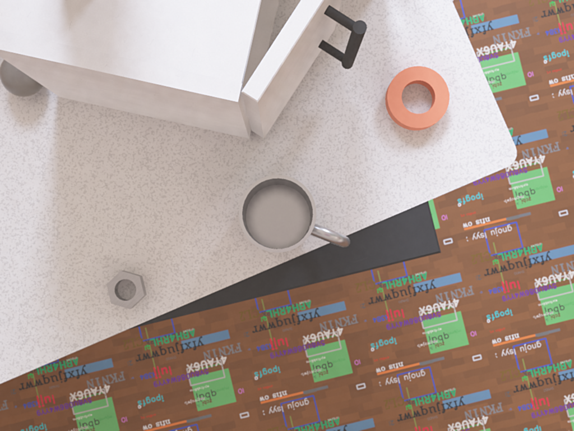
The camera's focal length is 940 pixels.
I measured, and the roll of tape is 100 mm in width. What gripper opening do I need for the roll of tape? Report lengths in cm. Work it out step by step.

Real size = 10.0 cm (from the question)
No estimate is needed, so the answer is 10.0 cm.
